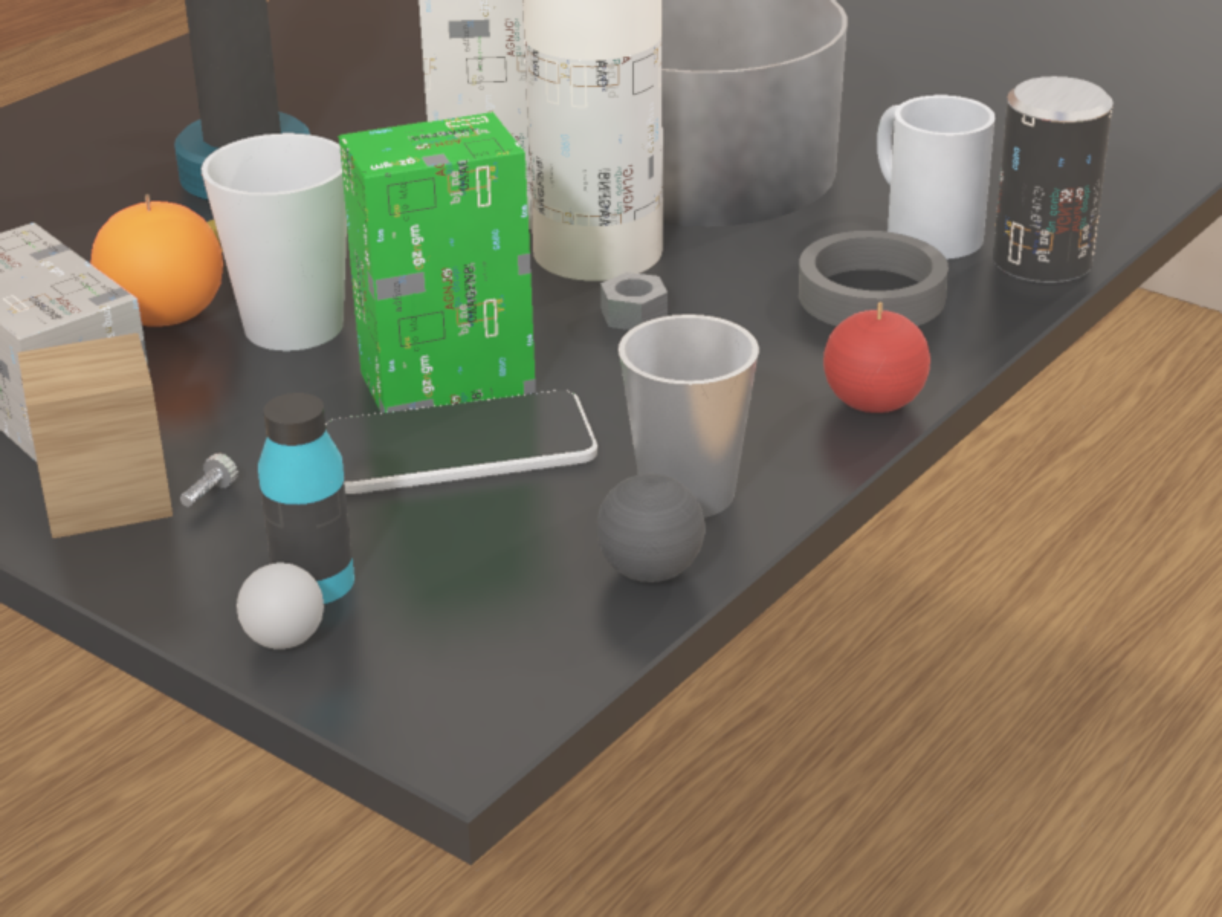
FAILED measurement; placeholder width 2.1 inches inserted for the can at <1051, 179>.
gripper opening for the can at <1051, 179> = 2.5 inches
